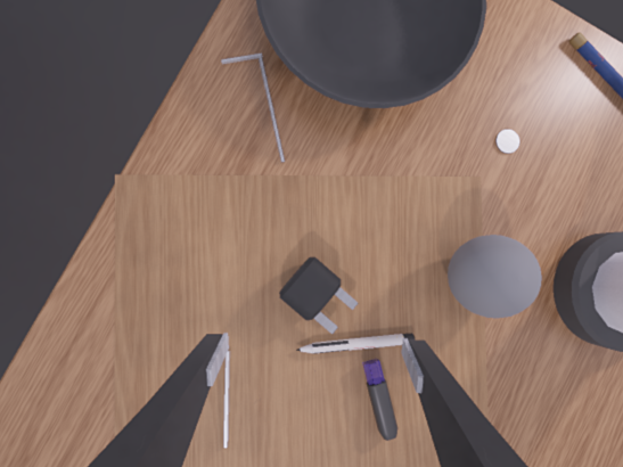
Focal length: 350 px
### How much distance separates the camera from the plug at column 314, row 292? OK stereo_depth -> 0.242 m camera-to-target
0.242 m, as you mentioned.

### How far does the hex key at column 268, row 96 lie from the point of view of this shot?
That's 0.273 m.

